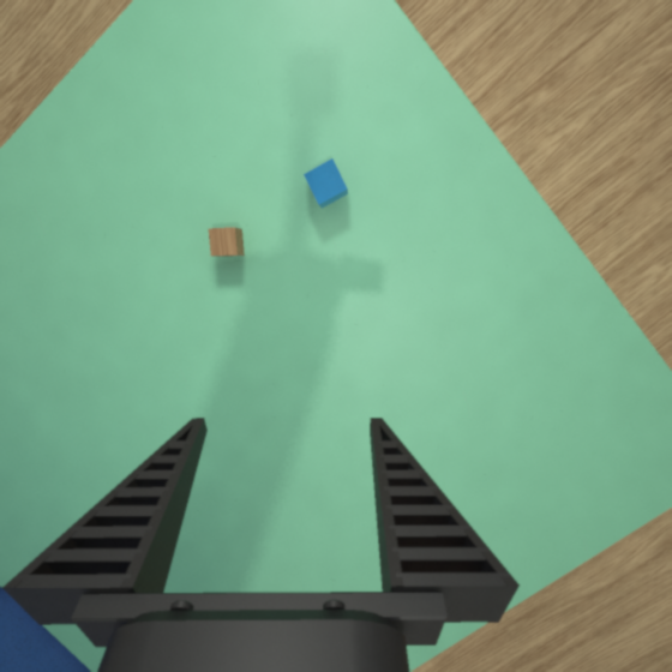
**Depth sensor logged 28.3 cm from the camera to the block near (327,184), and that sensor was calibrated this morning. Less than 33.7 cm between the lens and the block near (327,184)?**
yes

